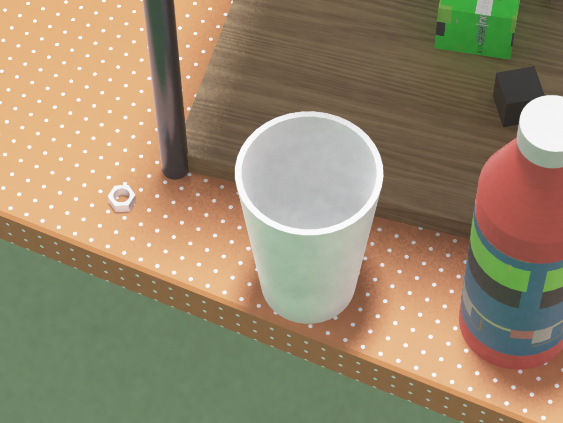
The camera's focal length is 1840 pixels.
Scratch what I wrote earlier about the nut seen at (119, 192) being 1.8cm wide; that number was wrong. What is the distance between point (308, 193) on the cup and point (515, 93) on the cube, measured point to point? 13.1cm
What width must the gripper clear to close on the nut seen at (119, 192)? 1.4cm
